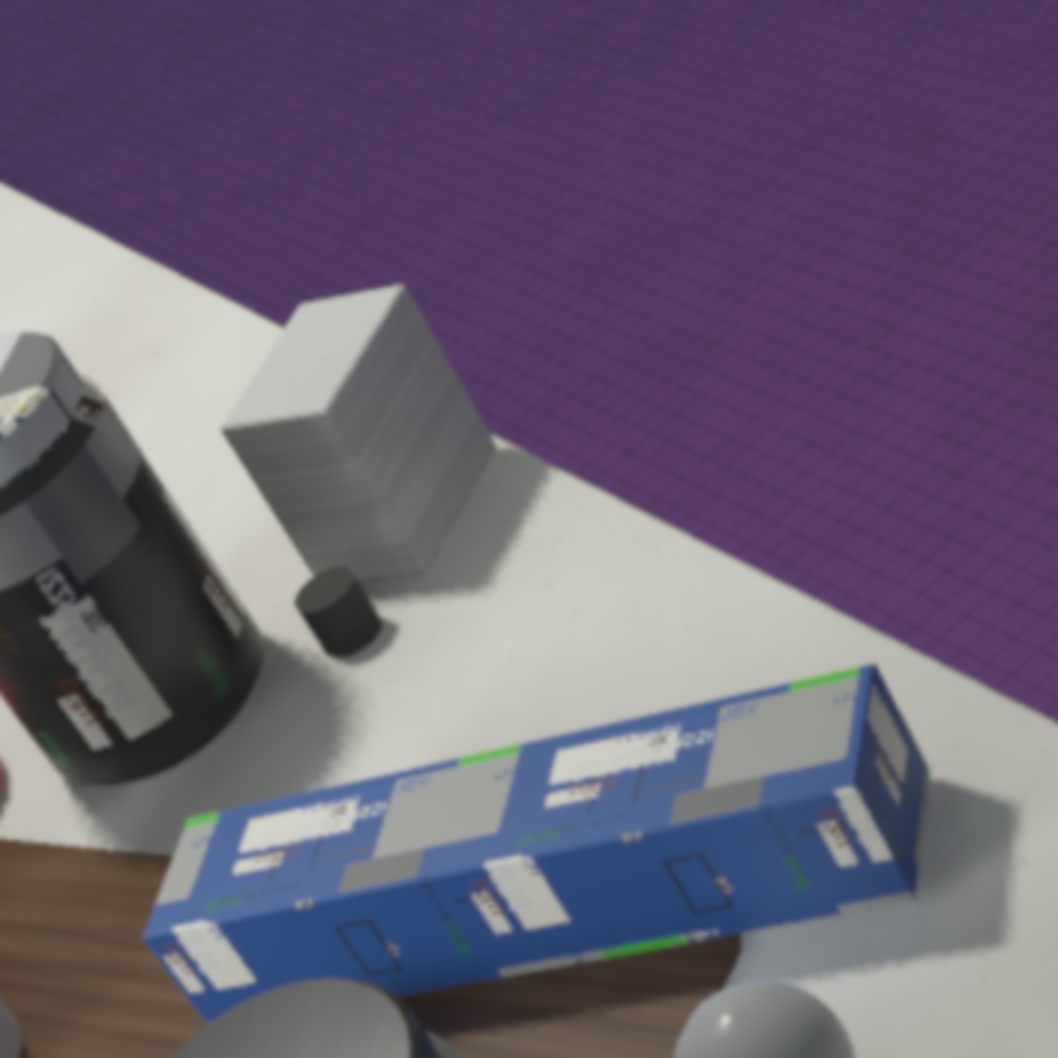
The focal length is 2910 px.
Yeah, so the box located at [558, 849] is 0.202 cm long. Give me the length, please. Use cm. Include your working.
0.202 cm can't be right, so I'll go by the picture.
Depth ≈ 72.3 cm
Opposite edges: (153, 949), (931, 773)
Size in the image = √((931 − 153)² + (949 − 773)²) = 798 px
Real size = depth × size in the image ÷ focal length = 72.3 × 798 ÷ 2910 = 19.8 cm
